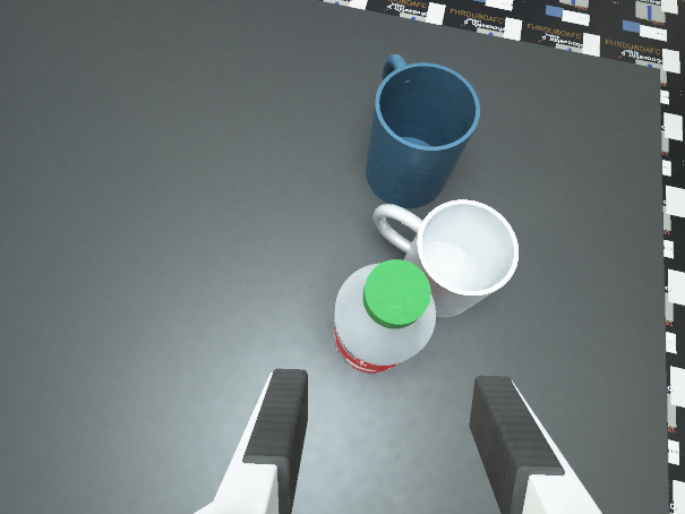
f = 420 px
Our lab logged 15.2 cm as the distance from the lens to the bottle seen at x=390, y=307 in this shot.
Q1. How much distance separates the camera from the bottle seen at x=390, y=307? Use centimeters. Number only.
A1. 15.2

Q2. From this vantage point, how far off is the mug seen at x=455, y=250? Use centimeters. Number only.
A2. 28.9

